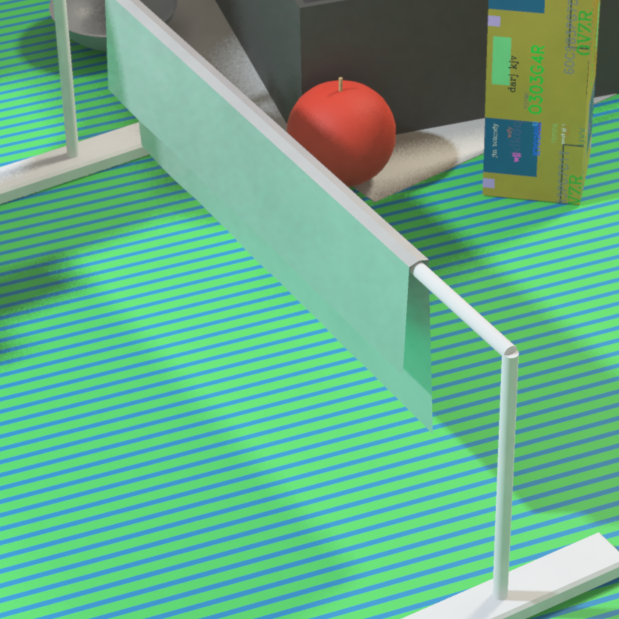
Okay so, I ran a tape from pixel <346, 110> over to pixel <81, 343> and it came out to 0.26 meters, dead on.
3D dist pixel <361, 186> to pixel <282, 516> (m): 0.36
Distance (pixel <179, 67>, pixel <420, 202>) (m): 0.27
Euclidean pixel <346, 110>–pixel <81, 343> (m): 0.26
